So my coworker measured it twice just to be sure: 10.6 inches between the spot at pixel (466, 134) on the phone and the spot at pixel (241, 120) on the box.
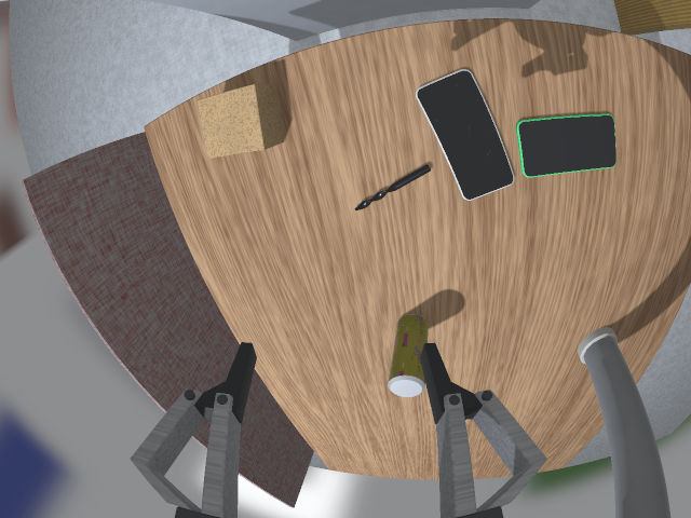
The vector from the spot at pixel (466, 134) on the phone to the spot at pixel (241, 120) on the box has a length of 10.6 inches.
